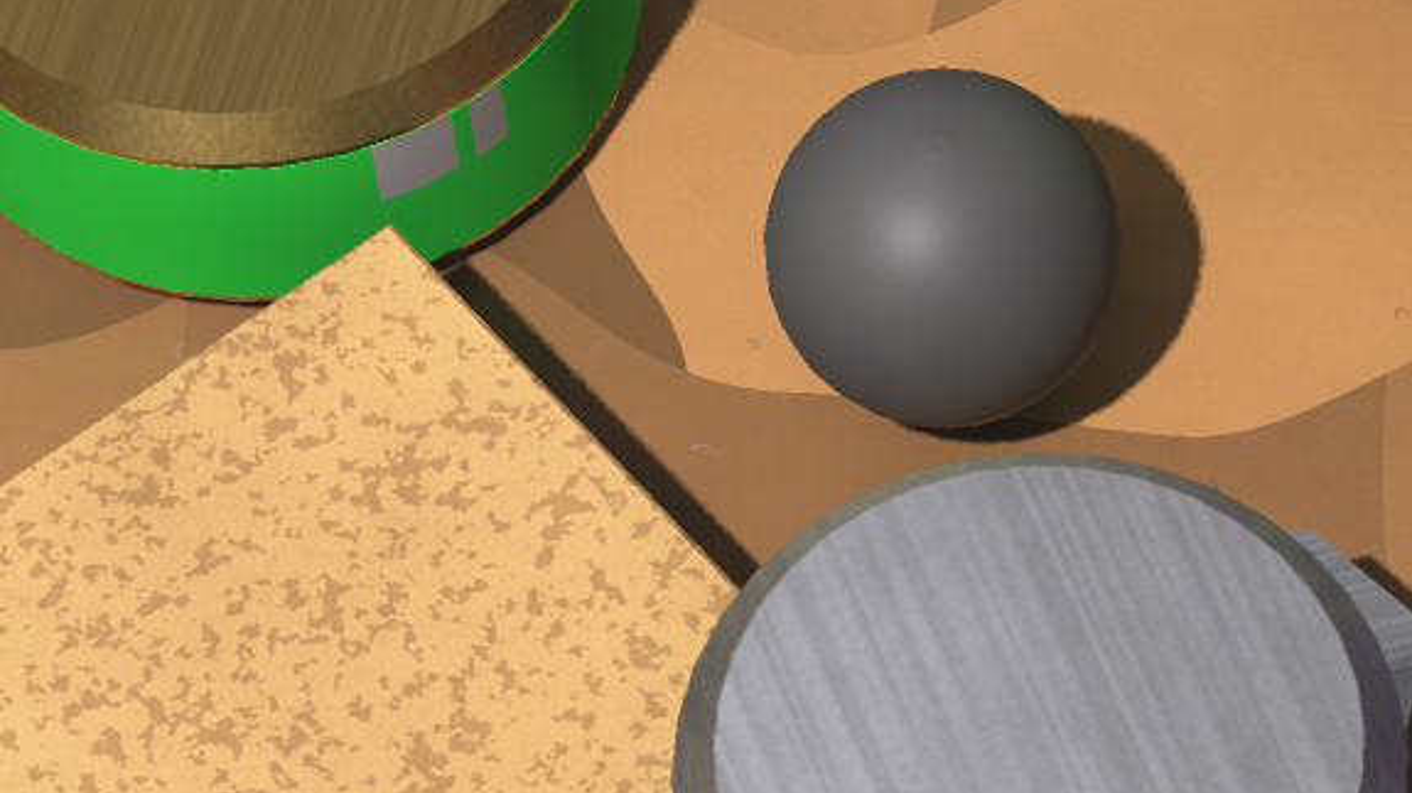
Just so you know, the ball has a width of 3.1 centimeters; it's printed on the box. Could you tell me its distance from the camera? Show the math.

Real size = 3.1 cm (as stated)
Edge pixels: (764, 249), (1121, 249)
Size in pixels = 1121 - 764 = 357 px
Focal length ≈ 6780 px
Distance = focal length · real size / size in pixels = 6780 · 3.1 / 357 = 58.9 cm
